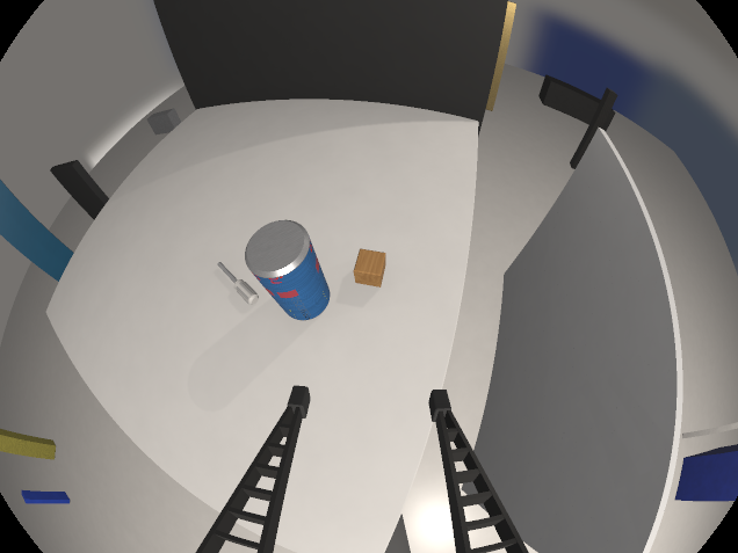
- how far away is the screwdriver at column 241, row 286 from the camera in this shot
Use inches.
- 13.2 in.
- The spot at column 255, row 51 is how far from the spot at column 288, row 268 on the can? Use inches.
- roughly 28.7 in
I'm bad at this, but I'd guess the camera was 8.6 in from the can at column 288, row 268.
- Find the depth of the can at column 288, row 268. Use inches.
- Depth: 8.8 in.
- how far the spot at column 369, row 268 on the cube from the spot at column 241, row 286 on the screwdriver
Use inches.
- They're about 6.9 in apart.
